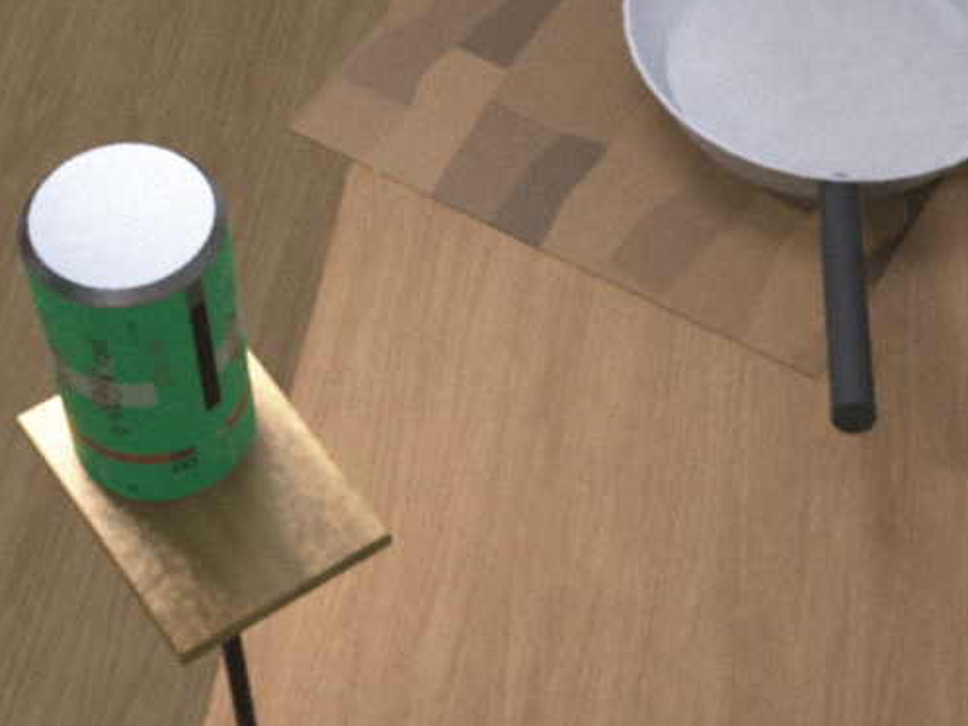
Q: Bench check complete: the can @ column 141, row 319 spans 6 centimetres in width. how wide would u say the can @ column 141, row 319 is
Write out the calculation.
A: True size = 6.0 cm (given)
So the width is 6.0 cm.
